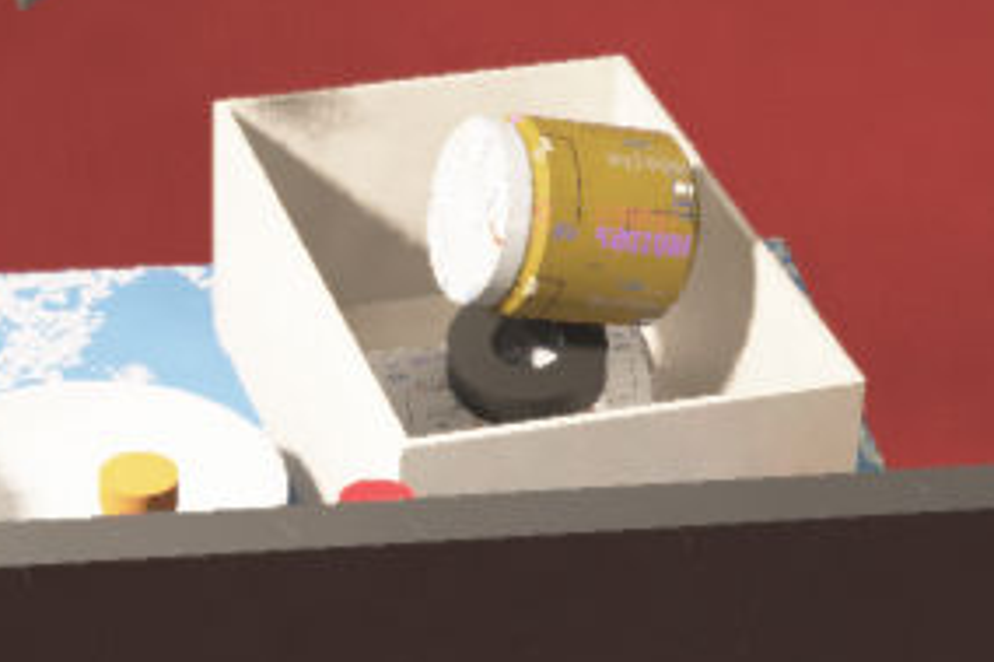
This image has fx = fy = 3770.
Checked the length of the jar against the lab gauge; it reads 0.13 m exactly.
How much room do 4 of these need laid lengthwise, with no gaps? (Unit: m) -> 0.52 m.
